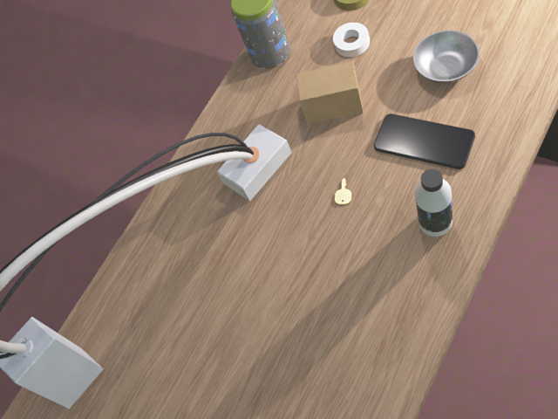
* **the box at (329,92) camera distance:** 46.7 in
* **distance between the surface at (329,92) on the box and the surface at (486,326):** 40.7 in
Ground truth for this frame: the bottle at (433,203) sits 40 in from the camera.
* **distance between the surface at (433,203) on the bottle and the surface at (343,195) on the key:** 7.5 in
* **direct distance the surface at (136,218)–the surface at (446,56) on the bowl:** 24 in
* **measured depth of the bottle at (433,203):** 40 in
